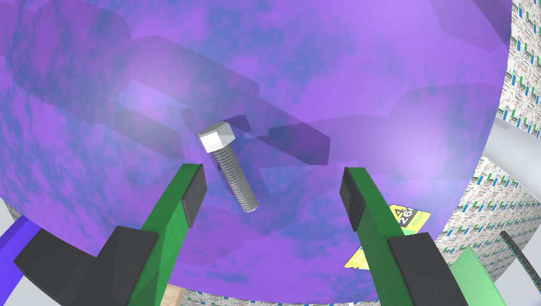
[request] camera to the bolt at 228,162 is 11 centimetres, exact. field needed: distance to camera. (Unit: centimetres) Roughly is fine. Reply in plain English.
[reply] That's 11 centimetres.
